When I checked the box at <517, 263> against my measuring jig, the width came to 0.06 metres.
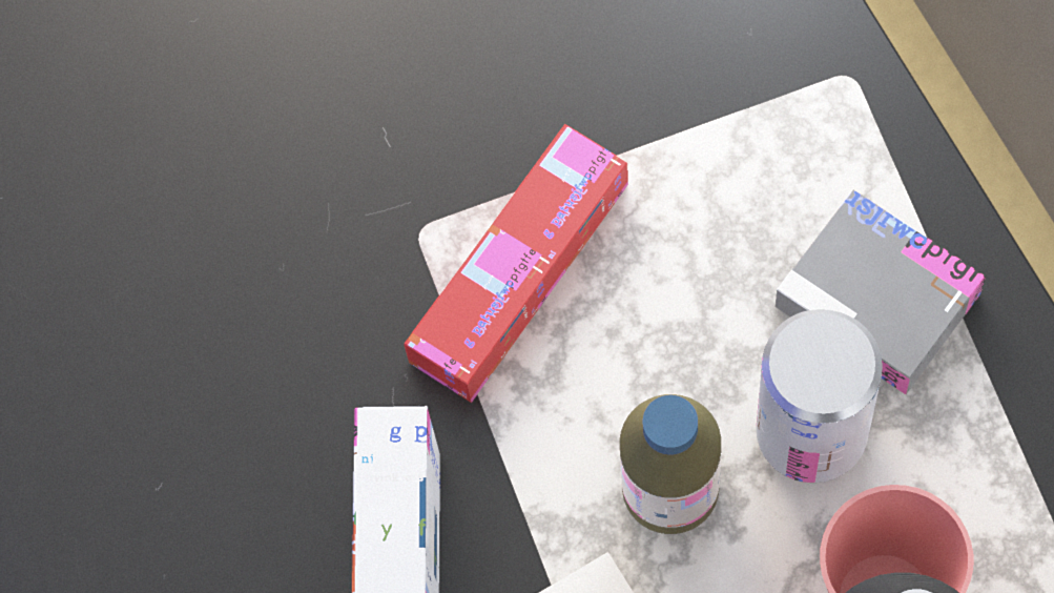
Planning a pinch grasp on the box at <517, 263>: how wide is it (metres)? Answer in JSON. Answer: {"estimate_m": 0.06}
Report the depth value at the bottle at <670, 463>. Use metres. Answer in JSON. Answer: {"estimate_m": 1.8}
